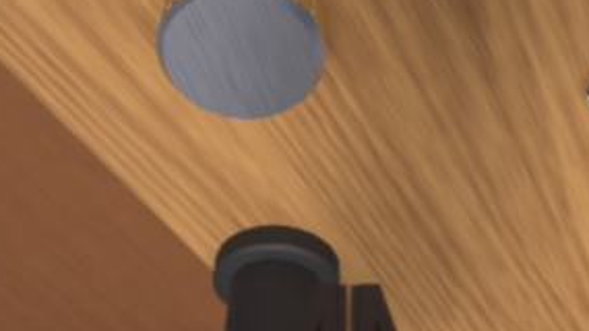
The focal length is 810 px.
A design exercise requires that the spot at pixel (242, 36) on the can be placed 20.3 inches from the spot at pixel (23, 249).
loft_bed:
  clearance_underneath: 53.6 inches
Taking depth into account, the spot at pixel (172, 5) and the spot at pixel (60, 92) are 4.6 inches apart.
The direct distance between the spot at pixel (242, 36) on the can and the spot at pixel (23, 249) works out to 55.5 inches.
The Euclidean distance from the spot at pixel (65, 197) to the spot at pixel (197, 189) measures 43.8 inches.
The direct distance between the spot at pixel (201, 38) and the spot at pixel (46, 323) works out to 63.5 inches.
